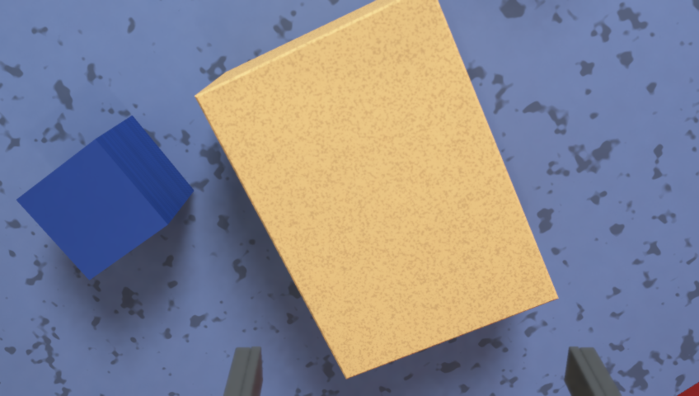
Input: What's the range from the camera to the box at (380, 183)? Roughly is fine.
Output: About 0.23 meters
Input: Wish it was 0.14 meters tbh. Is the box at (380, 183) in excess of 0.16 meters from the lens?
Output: Yes
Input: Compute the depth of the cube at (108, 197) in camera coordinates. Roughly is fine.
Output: About 0.25 meters
